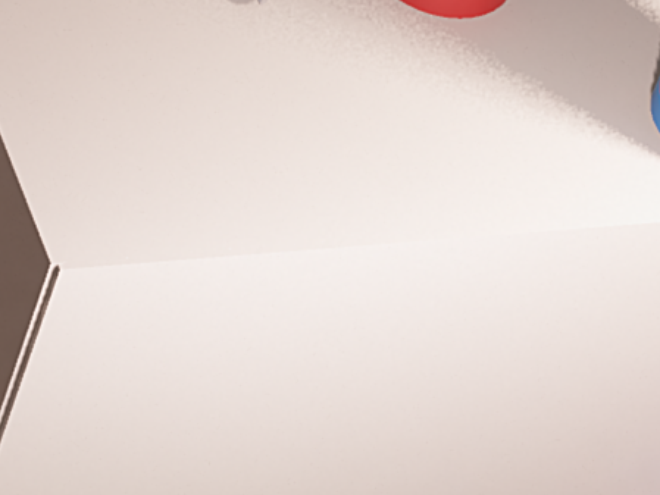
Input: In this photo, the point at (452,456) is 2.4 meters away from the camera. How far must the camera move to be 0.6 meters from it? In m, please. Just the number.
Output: 1.8
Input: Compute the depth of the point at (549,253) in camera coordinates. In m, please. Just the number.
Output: 2.3
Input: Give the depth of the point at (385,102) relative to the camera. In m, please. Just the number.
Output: 2.3
